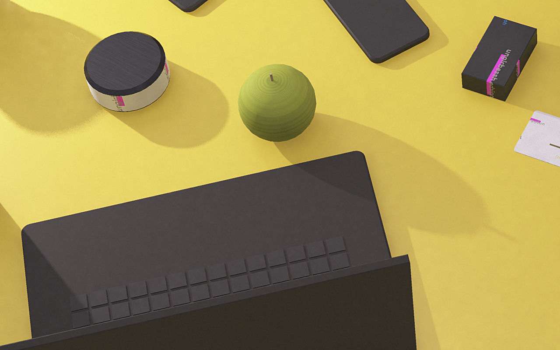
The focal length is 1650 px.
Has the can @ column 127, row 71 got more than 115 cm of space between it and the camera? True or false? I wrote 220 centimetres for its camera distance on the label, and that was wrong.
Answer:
true
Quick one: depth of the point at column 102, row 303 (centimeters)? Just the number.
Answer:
154
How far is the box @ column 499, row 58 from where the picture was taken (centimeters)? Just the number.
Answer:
163
